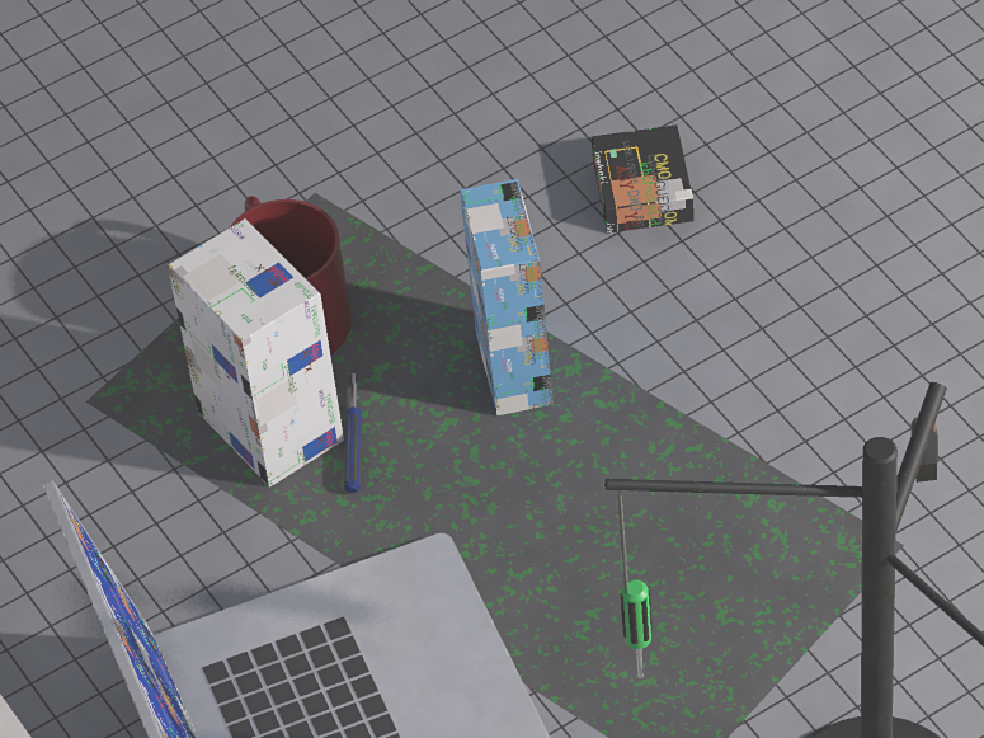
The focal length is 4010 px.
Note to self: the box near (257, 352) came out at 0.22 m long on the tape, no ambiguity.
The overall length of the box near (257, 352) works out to 0.22 m.
